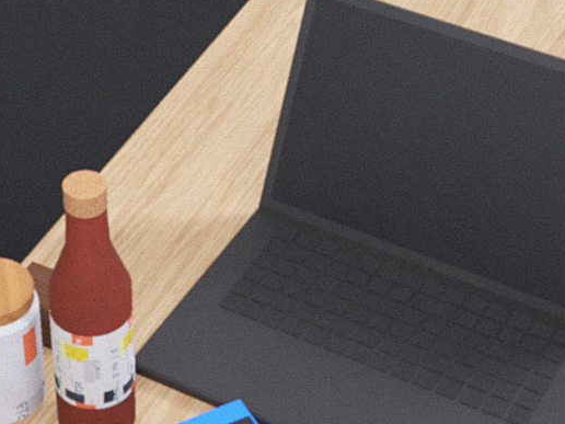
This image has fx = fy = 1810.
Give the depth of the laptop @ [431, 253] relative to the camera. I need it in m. 1.49 metres
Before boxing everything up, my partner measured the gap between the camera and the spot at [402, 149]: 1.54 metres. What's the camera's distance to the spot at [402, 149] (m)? 1.54 metres
